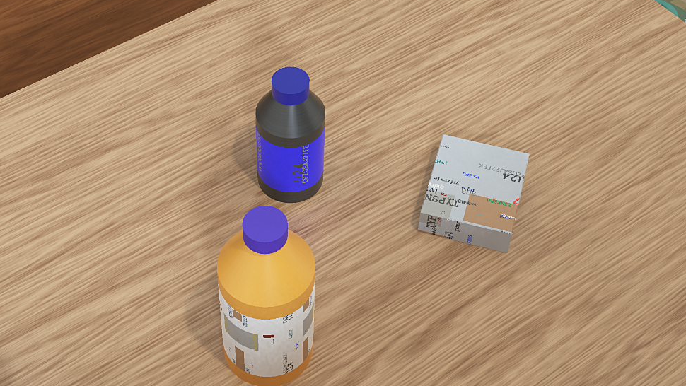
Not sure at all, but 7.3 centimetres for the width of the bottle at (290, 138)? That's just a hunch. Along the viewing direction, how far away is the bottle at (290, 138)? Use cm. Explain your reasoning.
True span ≈ 5.5 cm
Edge pixels: (256, 134), (324, 134)
Span in the image = 324 - 256 = 68 px
Focal length ≈ 1110 px
Depth = focal length · true span / span in the image = 1110 · 5.5 / 68 = 89.8 cm
